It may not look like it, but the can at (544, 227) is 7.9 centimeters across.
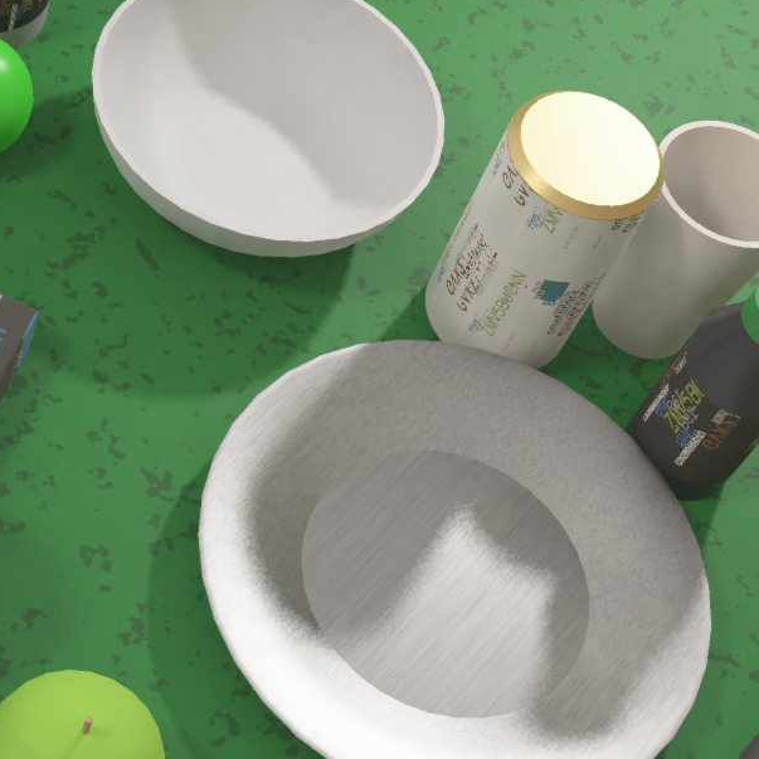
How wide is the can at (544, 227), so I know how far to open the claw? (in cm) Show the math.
True span = 7.9 cm (from the question)
No estimate is needed, so the answer is 7.9 cm.
